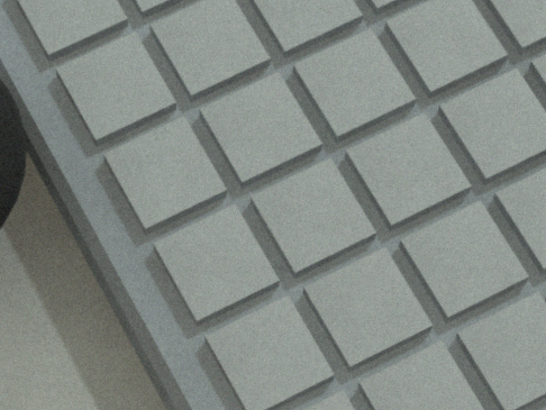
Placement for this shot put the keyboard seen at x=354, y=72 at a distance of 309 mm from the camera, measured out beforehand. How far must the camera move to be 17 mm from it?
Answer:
292 mm
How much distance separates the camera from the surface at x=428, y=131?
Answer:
306 mm
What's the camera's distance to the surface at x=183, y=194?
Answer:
300 mm
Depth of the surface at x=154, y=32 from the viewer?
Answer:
310 mm
